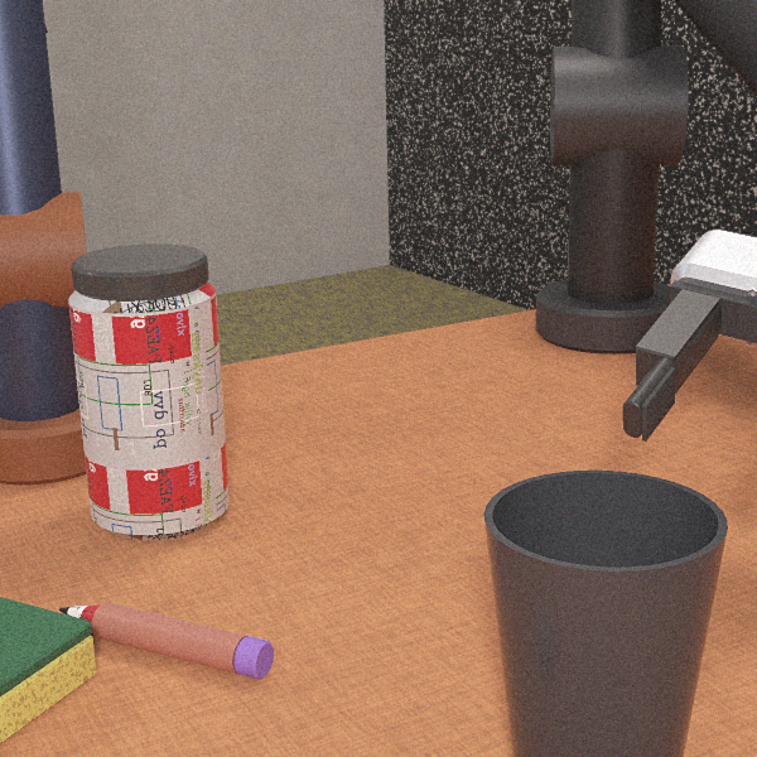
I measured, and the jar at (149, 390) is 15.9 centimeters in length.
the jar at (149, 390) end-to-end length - 15.9 centimeters
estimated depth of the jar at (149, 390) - 66.3 centimeters
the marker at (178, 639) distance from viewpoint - 56.9 centimeters
